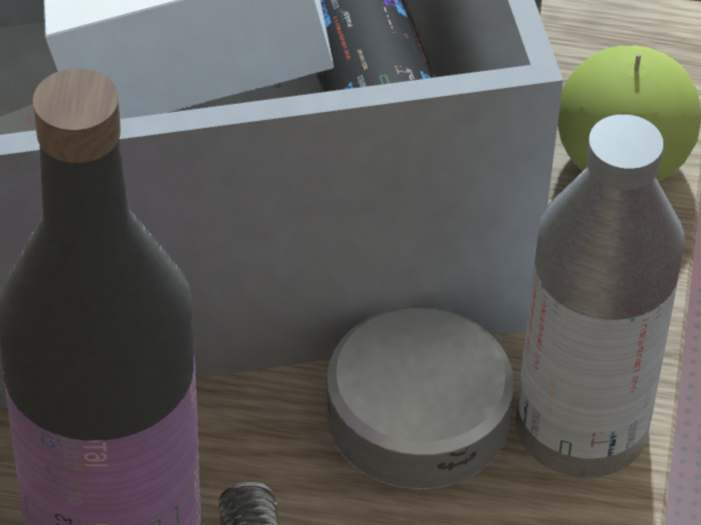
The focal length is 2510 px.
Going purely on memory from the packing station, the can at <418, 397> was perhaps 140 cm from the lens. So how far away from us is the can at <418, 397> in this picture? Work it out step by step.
Real size ≈ 8.4 cm
Edge pixels: (327, 398), (511, 398)
Size in the image = 511 − 327 = 184 px
Distance = focal length × real size ÷ size in the image = 2510 × 8.4 ÷ 184 = 114.6 cm
